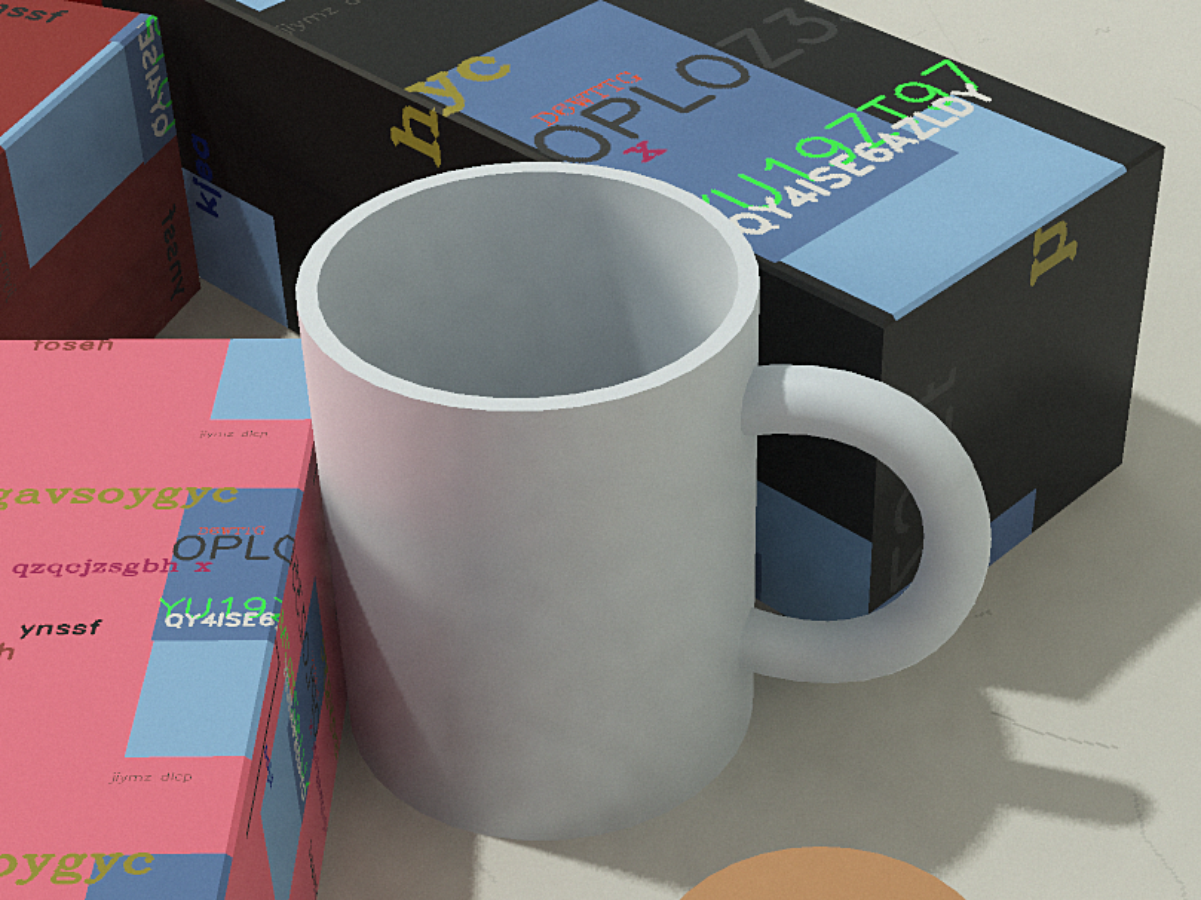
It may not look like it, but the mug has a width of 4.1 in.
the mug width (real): 4.1 in
